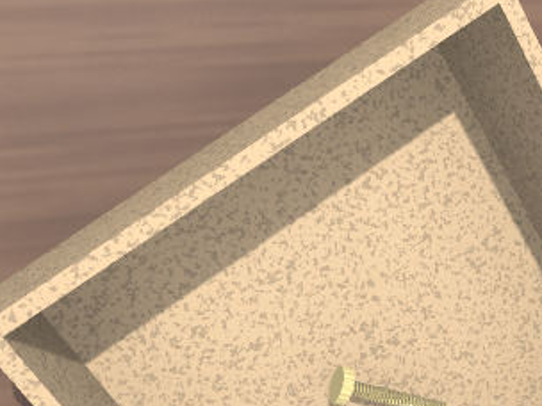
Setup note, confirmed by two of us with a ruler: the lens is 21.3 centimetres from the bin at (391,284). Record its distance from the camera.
21.3 centimetres.

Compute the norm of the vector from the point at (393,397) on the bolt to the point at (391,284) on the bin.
Around 3 centimetres.

